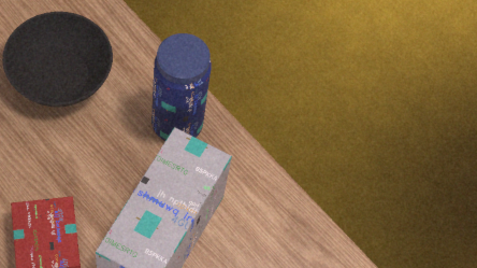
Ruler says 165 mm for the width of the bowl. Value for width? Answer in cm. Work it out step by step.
True span = 16.5 cm (from the question)
No estimate is needed, so the answer is 16.5 cm.
